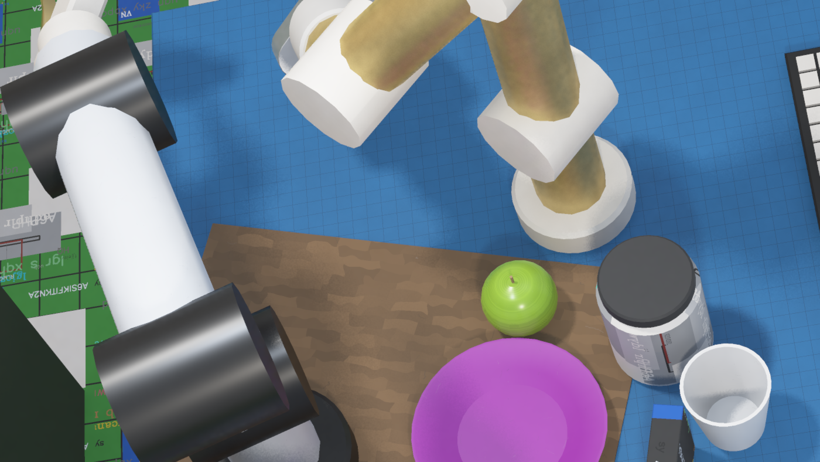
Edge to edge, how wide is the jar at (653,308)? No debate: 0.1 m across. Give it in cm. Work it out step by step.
Actual span: about 10.0 cm (as stated)
No estimate is needed, so the answer is 10.0 cm.
